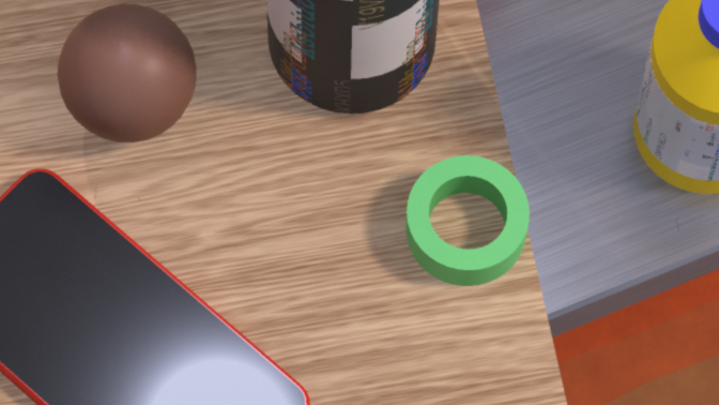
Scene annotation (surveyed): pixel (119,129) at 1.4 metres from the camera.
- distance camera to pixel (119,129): 1.4 metres
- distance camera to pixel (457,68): 1.46 metres
